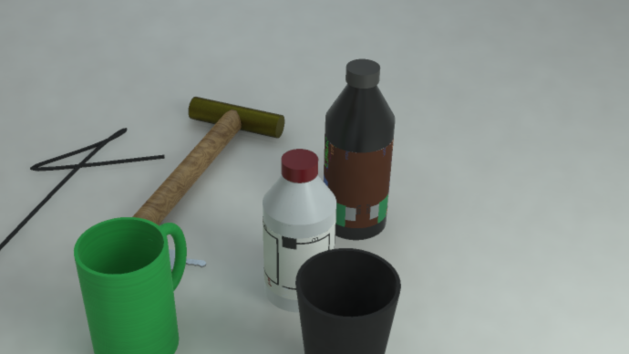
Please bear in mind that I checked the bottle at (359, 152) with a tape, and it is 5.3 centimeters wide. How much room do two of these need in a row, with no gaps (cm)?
10.6 cm.

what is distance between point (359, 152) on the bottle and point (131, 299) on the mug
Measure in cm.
21.4 cm.

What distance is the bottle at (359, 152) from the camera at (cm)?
65.3 cm.

